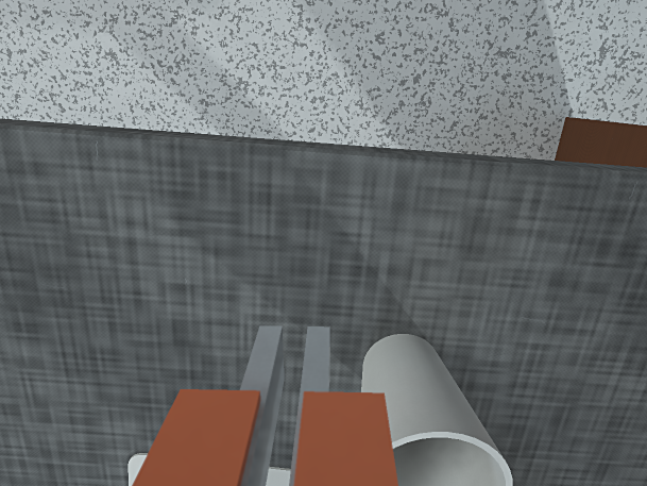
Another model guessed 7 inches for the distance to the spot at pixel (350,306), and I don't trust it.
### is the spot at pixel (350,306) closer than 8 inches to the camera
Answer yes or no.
No.

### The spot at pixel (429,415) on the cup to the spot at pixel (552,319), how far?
5 inches.

